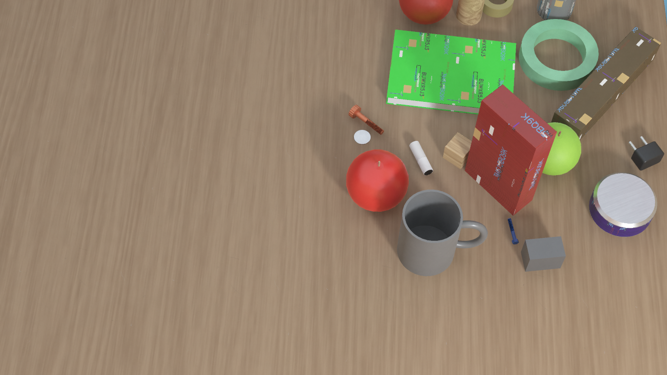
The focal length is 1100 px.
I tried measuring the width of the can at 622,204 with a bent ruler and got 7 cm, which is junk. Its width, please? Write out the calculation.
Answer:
Depth ≈ 146.4 cm
Edge pixels: (593, 190), (652, 219)
Apparent span = √((652 - 593)² + (219 - 190)²) = 66 px
Actual span = depth · apparent span / focal length = 146.4 · 66 / 1100 = 8.8 cm
